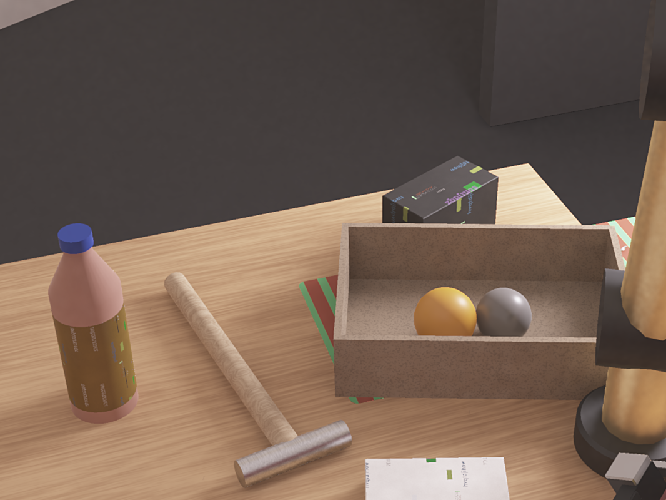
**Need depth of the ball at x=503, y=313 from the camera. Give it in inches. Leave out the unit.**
48.4

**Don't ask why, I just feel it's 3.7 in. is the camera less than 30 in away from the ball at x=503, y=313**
No.

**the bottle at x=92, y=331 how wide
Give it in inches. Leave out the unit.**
2.6

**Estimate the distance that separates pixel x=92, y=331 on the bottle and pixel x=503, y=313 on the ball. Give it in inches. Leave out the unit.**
16.2

